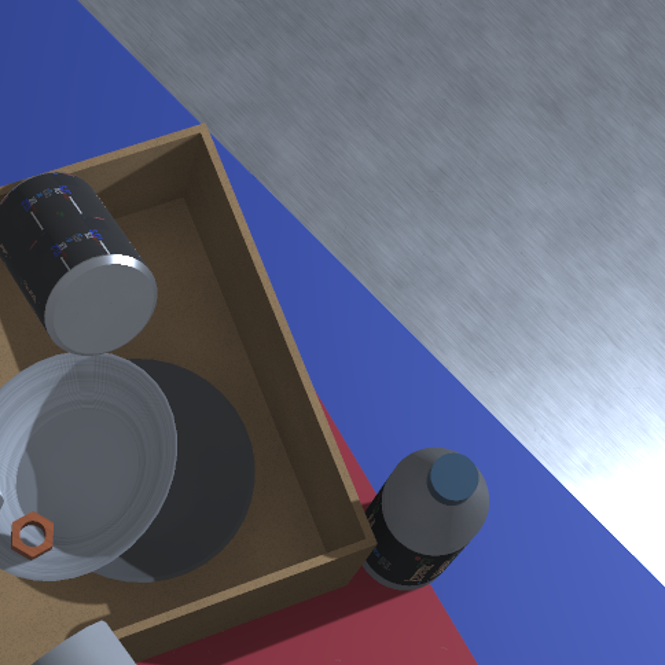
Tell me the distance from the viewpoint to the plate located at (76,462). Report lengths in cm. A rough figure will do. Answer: 158 centimetres
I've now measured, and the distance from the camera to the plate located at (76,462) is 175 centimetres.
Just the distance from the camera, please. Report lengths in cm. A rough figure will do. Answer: 175 centimetres
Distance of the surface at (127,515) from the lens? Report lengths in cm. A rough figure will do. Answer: 171 centimetres
